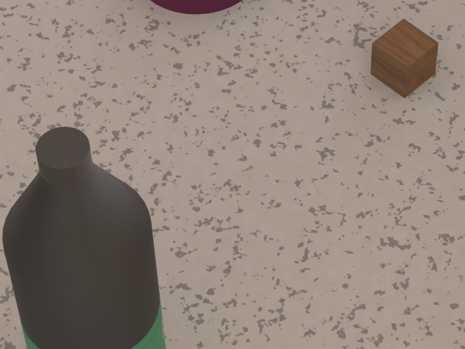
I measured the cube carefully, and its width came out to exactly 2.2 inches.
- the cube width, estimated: 2.2 inches
